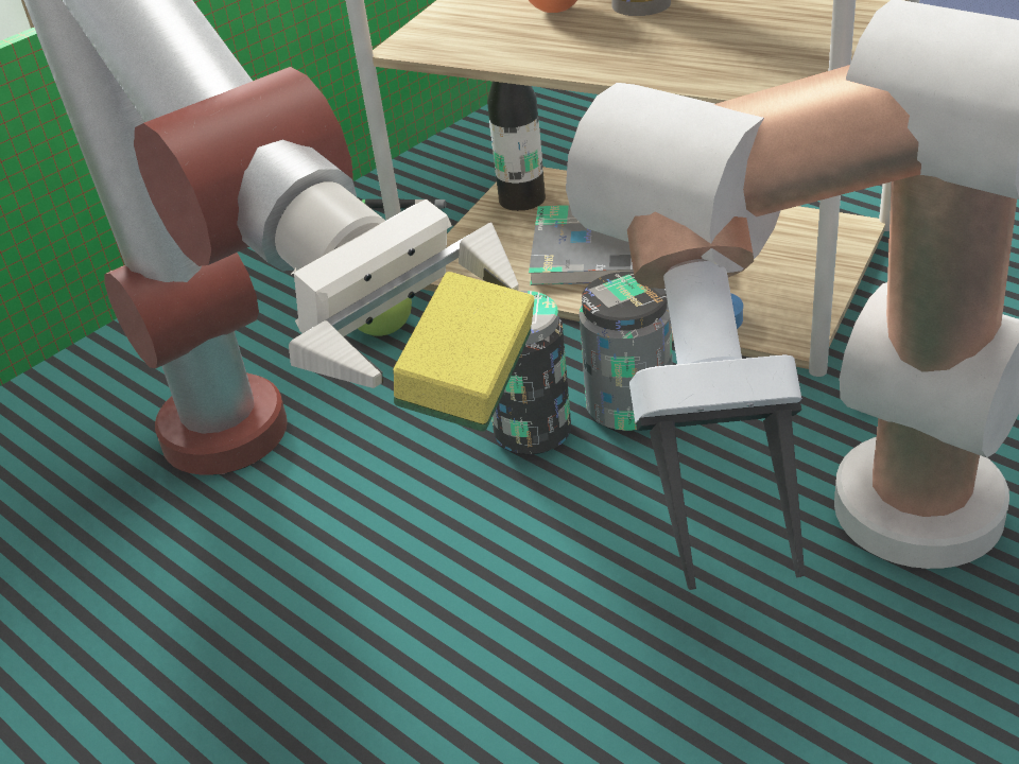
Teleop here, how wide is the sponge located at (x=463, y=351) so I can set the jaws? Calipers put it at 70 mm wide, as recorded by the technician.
70 mm
